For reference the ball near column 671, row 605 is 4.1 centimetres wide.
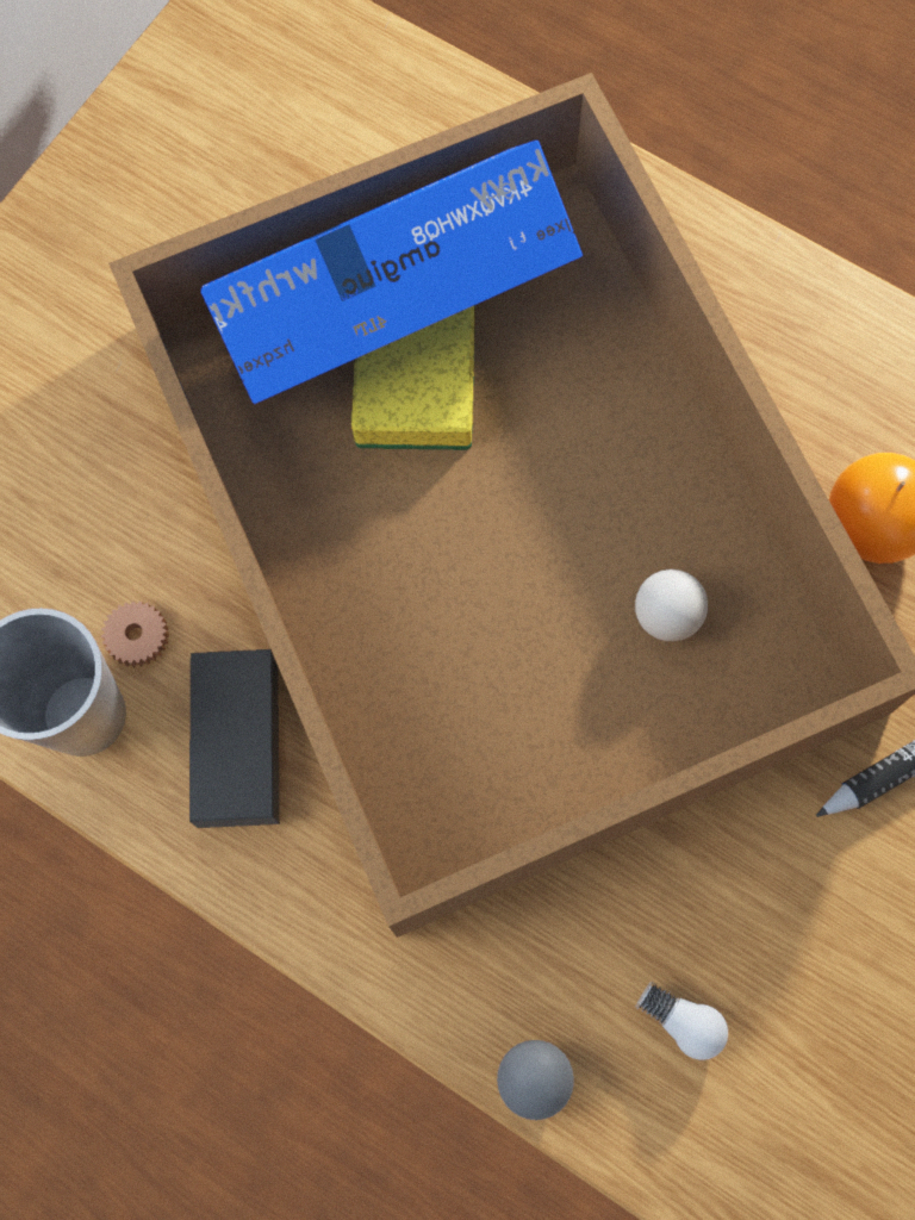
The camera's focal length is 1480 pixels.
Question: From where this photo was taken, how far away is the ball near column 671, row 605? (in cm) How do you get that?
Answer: Real span: about 4.1 cm (your figure)
Opposite edges: (635, 605), (707, 605)
Span in pixels = 707 - 635 = 72 px
Depth = focal length * real span / span in pixels = 1480 * 4.1 / 72 = 84.3 cm
